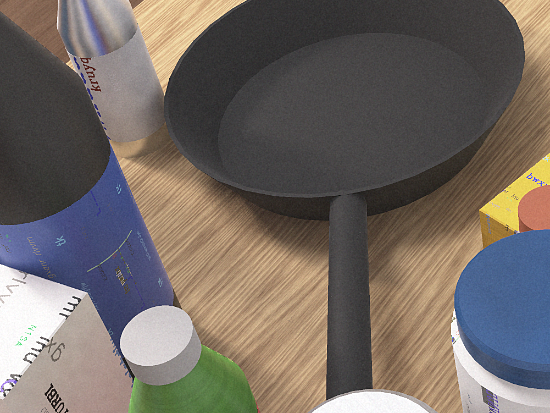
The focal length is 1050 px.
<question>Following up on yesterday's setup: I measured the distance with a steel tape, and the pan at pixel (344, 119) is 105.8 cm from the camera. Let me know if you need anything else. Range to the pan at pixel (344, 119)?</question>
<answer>It's 105.8 cm, as stated.</answer>
